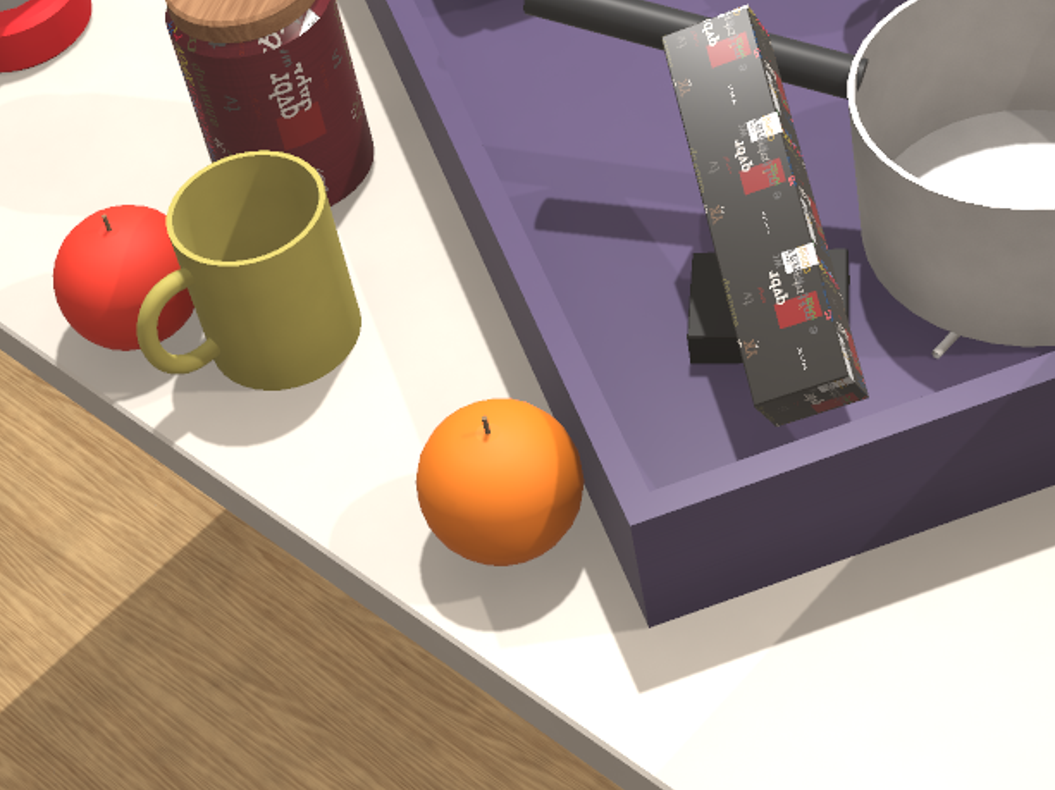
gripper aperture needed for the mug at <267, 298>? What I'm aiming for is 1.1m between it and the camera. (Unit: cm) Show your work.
Depth ≈ 114.1 cm
Edge pixels: (175, 254), (352, 285)
Span in pixels = sqrt((352 - 175)^2 + (285 - 254)^2) = 180 px
Focal length ≈ 2300 px
Real span = depth * span in pixels / focal length = 114.1 * 180 / 2300 = 8.9 cm
